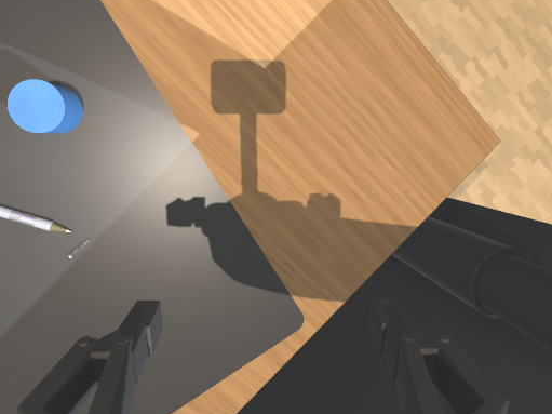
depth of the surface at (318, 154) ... 17.5 inches
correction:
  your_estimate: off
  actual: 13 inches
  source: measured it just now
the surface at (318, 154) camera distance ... 13 inches
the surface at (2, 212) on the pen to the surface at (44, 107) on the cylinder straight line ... 3.6 inches
